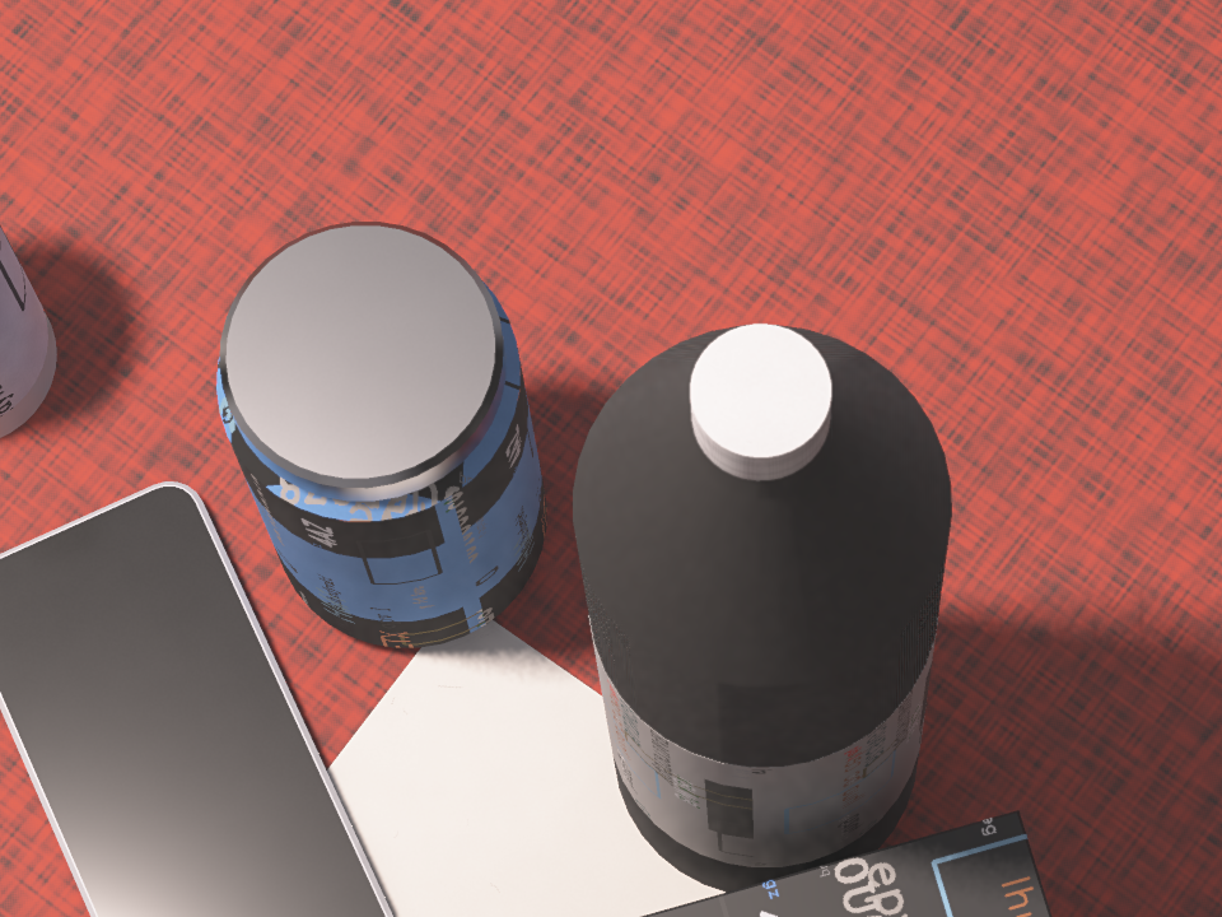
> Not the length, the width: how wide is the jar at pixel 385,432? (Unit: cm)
Approximately 7.6 centimetres.
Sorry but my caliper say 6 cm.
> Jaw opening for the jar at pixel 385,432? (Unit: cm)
6 centimetres
